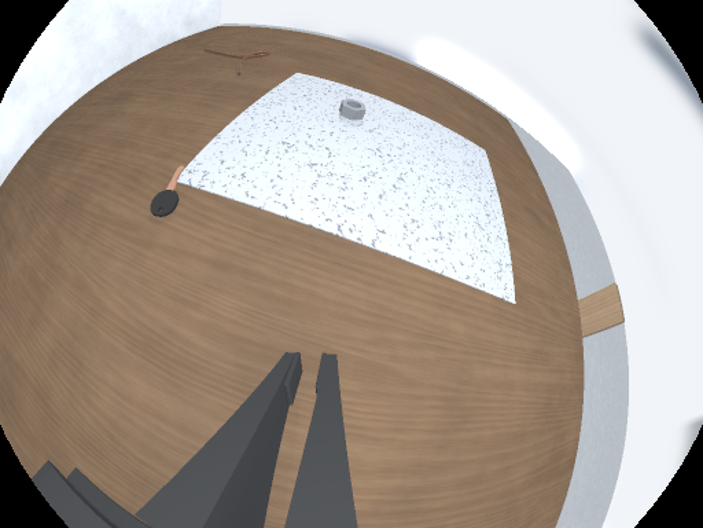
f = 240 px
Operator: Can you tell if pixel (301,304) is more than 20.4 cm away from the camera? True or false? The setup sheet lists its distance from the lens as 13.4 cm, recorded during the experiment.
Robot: False.
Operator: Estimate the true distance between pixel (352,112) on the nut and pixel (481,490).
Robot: Approximately 36.1 cm.
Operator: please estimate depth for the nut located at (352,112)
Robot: Approximately 22 cm.
